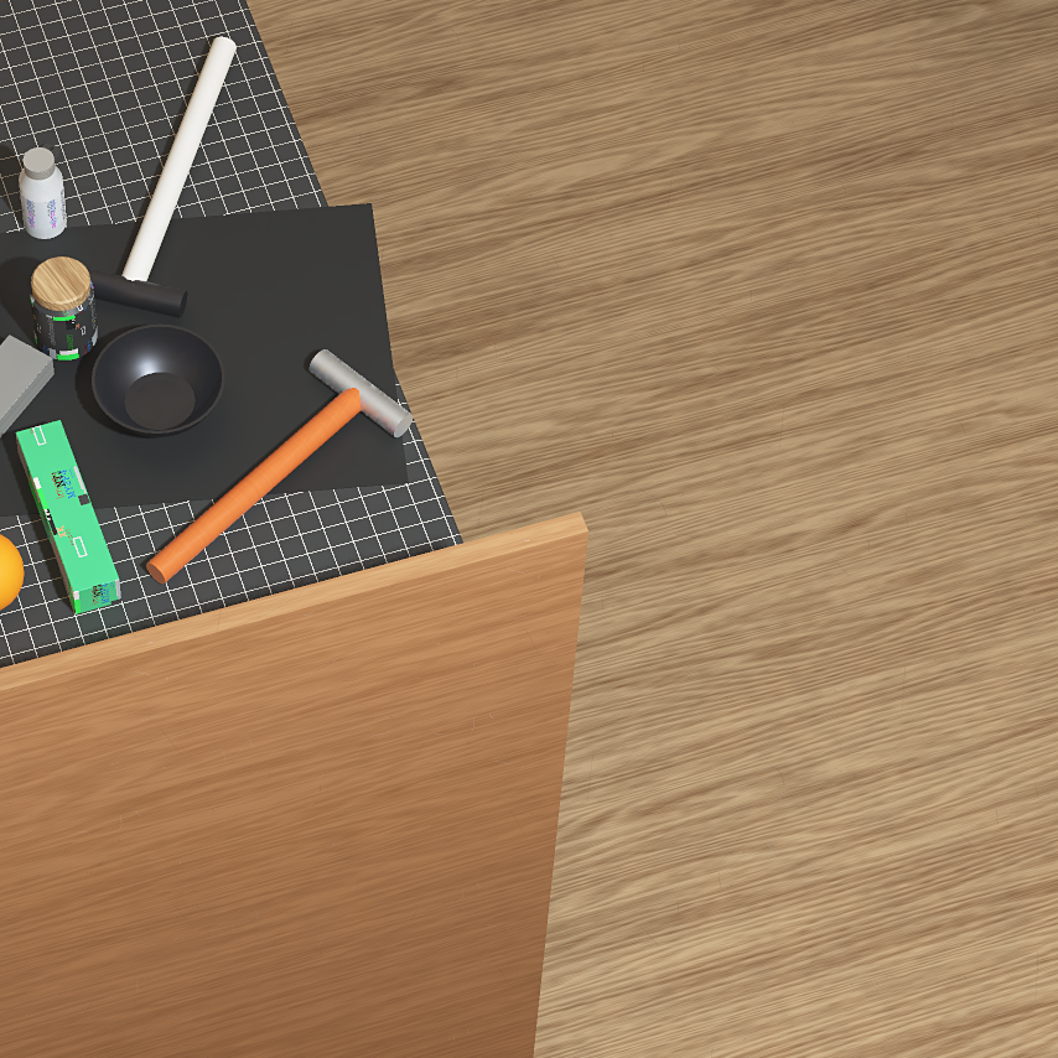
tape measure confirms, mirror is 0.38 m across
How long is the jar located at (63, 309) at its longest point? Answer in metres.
0.1 m
